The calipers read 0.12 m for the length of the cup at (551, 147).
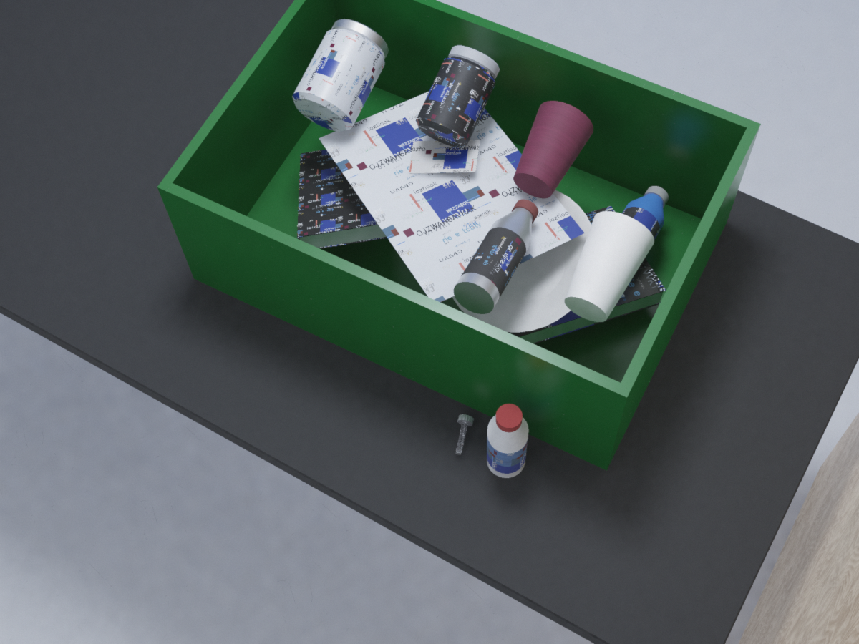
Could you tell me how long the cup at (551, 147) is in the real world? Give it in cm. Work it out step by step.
Physical size ≈ 12.0 cm (as stated)
There's nothing to calculate: the length is 12.0 cm.
